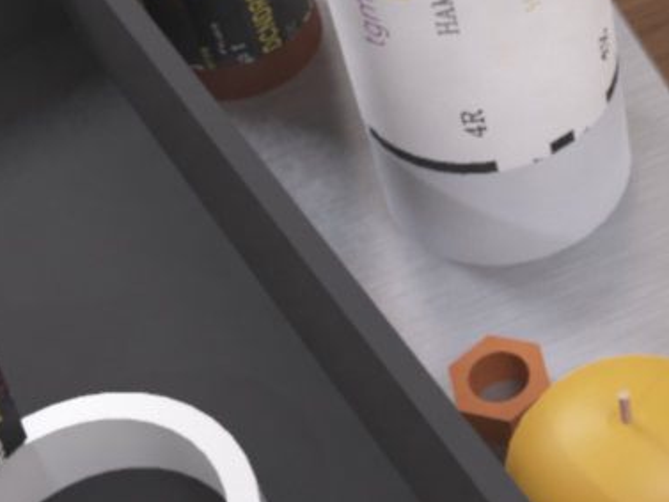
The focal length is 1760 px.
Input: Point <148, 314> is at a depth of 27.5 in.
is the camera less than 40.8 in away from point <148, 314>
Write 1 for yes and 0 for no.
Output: 1
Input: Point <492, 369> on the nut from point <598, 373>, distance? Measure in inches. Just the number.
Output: 3.8
